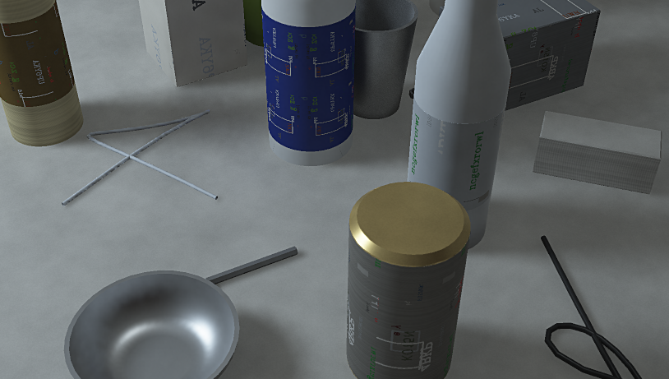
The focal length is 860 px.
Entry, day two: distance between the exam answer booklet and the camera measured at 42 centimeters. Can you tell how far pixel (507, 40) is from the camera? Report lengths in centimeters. I'd say 69.6 centimeters.
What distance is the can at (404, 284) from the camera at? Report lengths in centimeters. Looks like 45.4 centimeters.
